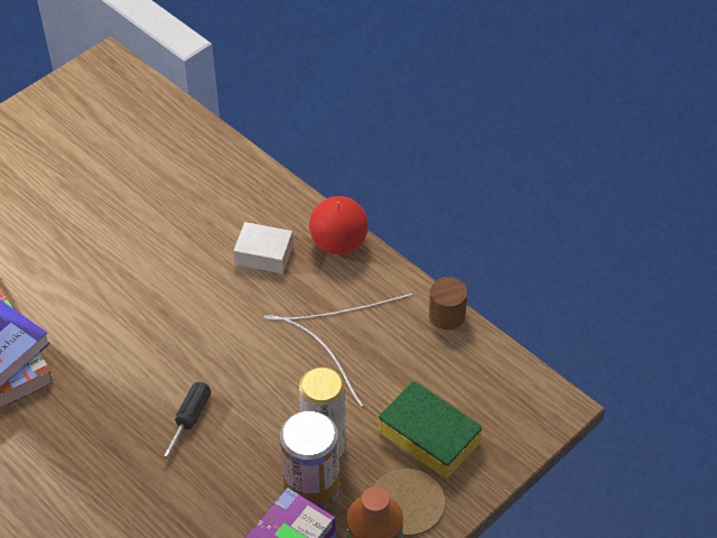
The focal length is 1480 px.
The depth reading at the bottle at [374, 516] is 1.61 metres.
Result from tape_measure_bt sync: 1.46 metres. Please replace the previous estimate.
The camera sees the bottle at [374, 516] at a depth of 1.46 metres.
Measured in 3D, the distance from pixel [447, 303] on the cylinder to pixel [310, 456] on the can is 0.3 metres.
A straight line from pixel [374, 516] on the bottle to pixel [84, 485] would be 0.35 metres long.
